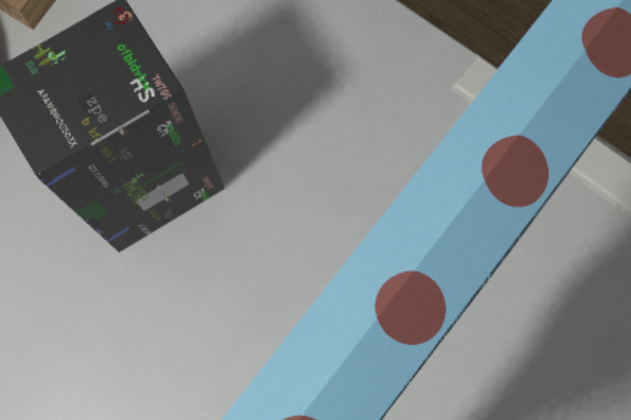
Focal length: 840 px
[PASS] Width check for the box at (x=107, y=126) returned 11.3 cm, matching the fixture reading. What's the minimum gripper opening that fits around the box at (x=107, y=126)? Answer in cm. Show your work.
Real size = 11.3 cm (as stated)
Answer: 11.3 cm
